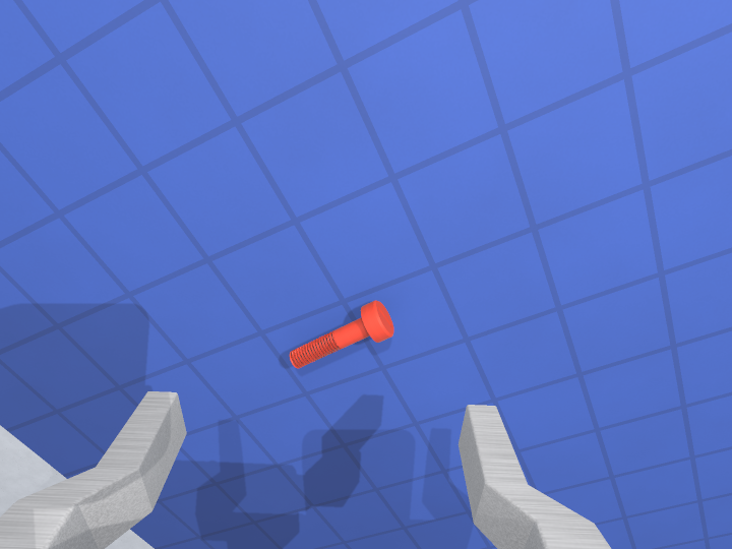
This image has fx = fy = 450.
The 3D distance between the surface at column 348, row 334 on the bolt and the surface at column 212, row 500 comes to 14.6 centimeters.
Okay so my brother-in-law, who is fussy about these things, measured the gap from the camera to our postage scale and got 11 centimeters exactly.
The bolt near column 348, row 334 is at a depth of 17.2 centimeters.
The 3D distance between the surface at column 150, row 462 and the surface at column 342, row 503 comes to 15.2 centimeters.
